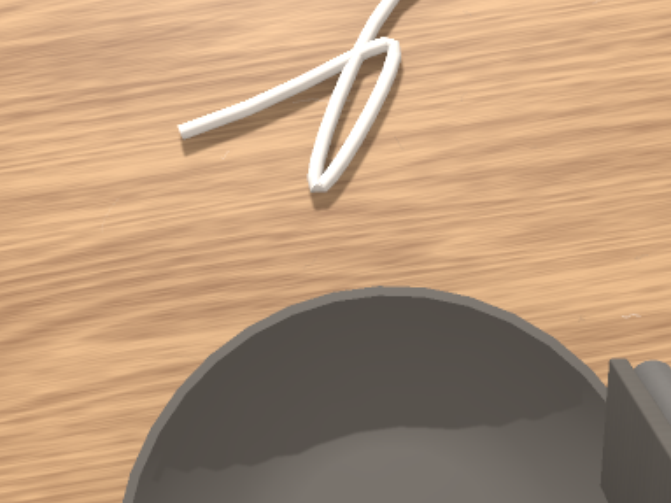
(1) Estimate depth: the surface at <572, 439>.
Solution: 34.9cm
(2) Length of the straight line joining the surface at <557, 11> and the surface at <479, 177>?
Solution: 6.7cm
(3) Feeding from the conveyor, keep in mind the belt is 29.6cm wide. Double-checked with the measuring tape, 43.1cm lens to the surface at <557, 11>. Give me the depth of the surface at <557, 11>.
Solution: 43.1cm
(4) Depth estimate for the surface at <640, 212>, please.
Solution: 40.6cm
